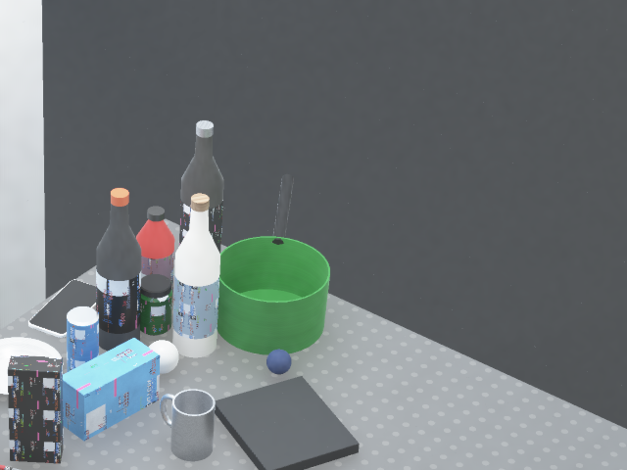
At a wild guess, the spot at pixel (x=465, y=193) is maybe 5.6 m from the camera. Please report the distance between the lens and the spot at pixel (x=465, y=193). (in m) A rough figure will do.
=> 5.4
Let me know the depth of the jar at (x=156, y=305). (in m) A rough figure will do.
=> 3.4
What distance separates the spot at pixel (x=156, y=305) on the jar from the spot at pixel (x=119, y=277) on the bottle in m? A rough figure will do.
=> 0.1
